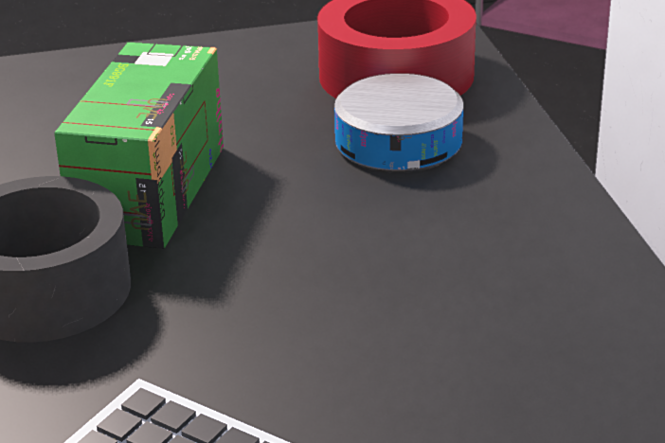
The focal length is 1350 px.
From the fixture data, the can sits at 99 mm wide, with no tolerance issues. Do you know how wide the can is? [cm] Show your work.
Real span ~ 9.9 cm (as stated)
Answer: 9.9 cm
